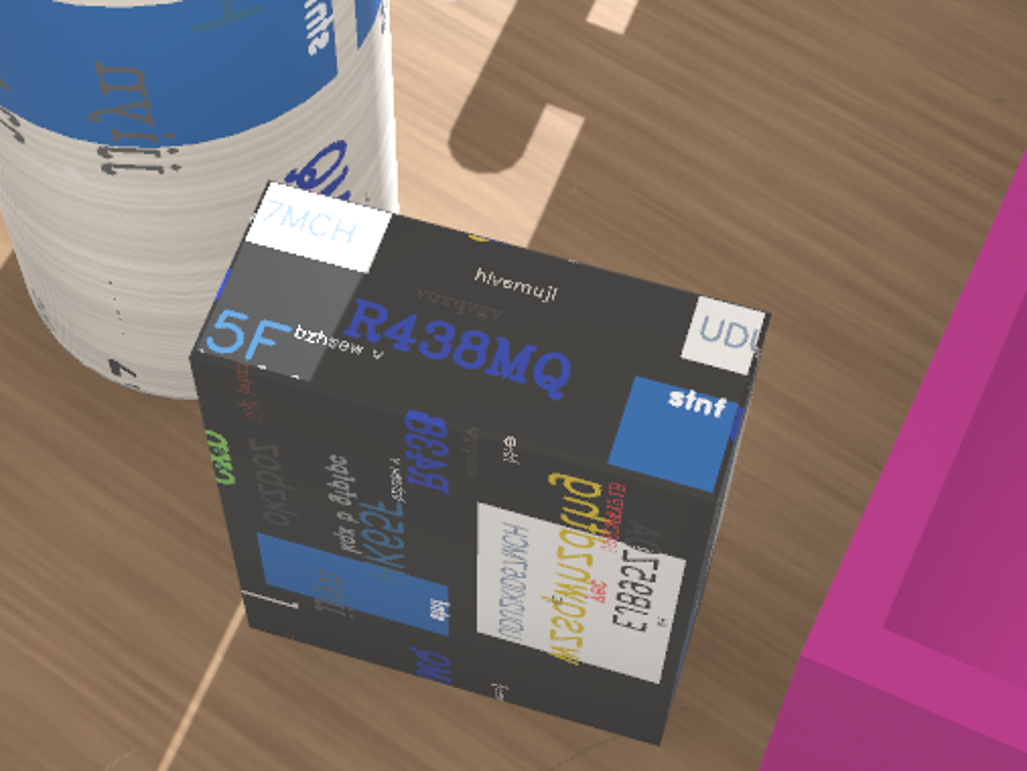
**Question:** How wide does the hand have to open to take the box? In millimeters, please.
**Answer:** Around 69 millimetres

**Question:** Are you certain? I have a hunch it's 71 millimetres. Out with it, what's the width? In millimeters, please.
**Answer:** Around 69 millimetres

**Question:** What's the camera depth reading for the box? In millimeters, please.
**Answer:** Around 259 millimetres

